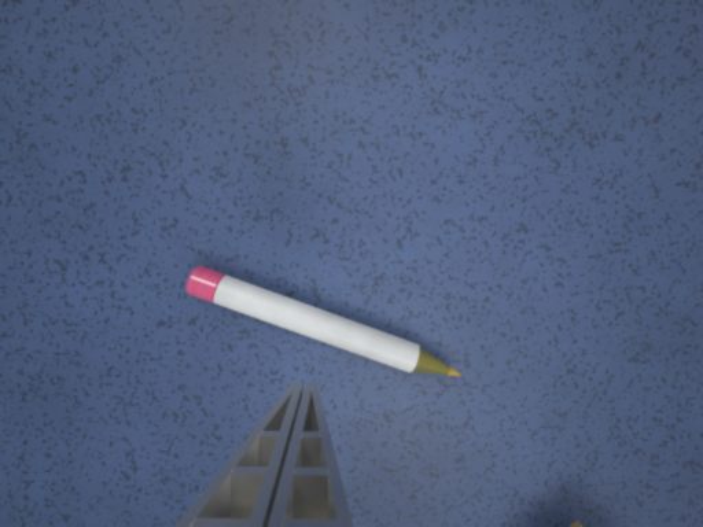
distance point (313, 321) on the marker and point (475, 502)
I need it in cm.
14.2
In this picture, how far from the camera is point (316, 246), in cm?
18.7
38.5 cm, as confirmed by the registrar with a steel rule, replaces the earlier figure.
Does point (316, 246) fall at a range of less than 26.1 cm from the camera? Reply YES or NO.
NO.
